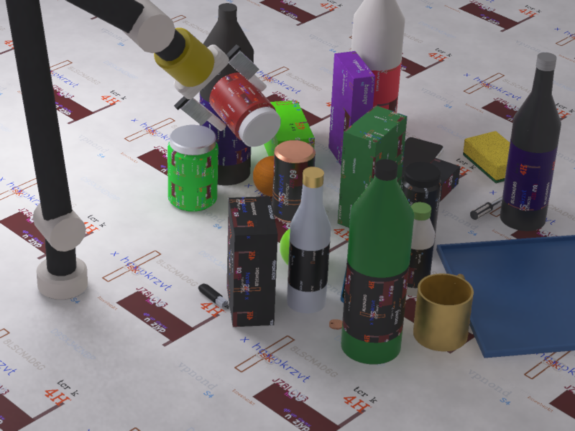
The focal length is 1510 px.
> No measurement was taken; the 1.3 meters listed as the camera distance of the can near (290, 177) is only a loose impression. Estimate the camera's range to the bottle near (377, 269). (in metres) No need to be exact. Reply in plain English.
The camera is 2.1 meters from the bottle near (377, 269).
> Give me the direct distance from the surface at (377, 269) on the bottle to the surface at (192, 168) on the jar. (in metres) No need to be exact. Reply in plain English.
They're about 0.5 meters apart.
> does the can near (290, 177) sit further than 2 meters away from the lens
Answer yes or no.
Yes.
